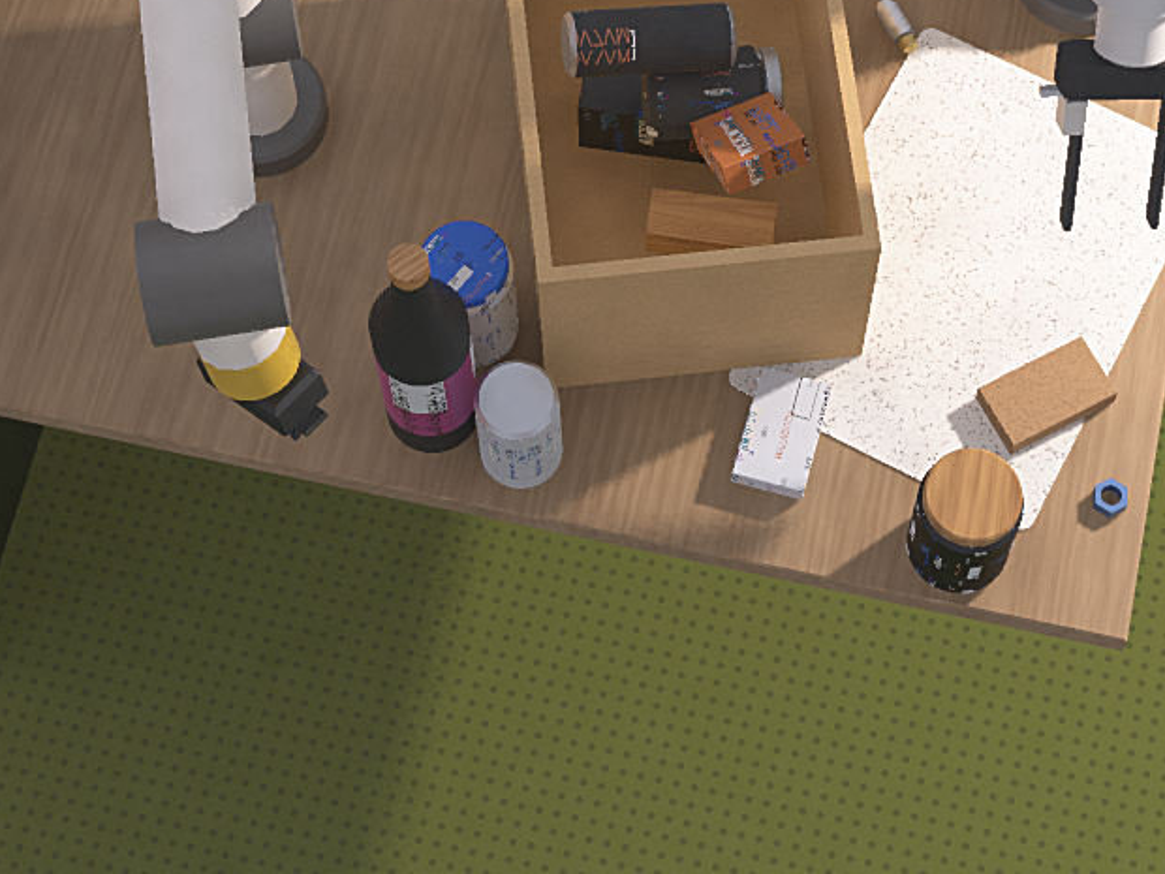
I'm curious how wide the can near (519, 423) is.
Probably around 0.06 metres.
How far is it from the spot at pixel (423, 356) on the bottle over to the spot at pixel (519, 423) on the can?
Looks like 0.11 metres.
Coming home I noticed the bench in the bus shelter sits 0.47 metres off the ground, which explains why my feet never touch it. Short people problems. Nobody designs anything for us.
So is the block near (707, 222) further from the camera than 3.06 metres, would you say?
no
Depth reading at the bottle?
Roughly 2.22 metres from the viewpoint.
